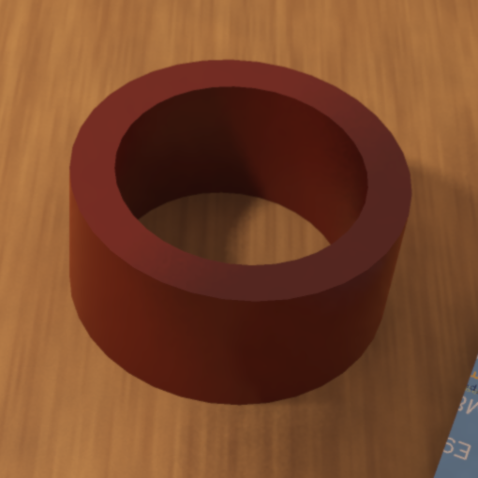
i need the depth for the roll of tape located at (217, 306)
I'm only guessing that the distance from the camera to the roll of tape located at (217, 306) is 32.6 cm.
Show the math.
True span ~ 9.8 cm
Edges: (69, 231), (404, 231)
Apparent span = 404 - 69 = 335 px
Focal length ~ 1380 px
Distance from the camera = focal length * true span / apparent span = 1380 * 9.8 / 335 = 40.4 cm
